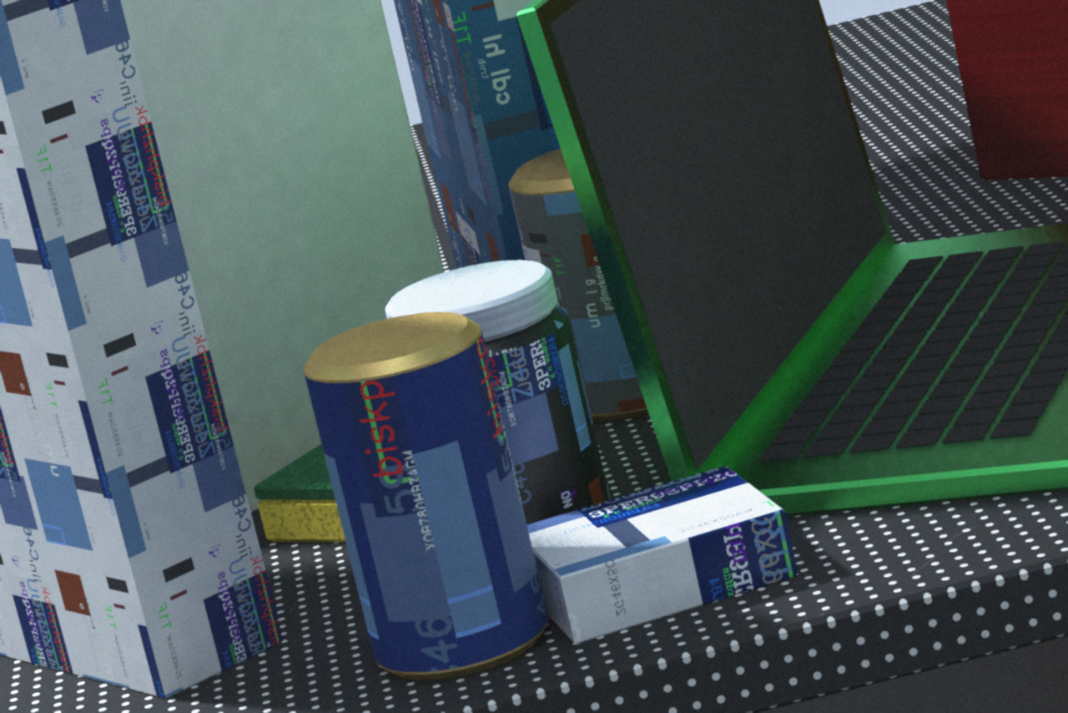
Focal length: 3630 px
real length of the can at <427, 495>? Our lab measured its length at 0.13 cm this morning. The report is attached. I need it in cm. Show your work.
0.13 cm can't be right, so I'll go by the picture.
Distance ≈ 132.4 cm
Opposite edges: (385, 319), (468, 674)
Size in the image = √((468 - 385)² + (674 - 319)²) = 365 px
True size = distance × size in the image / focal length = 132.4 × 365 / 3630 = 13.3 cm
